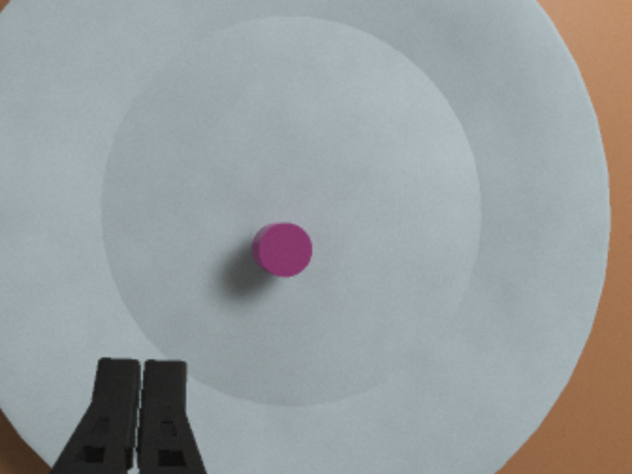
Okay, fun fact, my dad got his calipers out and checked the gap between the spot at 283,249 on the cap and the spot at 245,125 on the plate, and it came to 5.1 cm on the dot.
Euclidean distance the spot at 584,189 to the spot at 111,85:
19.9 cm
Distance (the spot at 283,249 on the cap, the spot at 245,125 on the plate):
5.1 cm
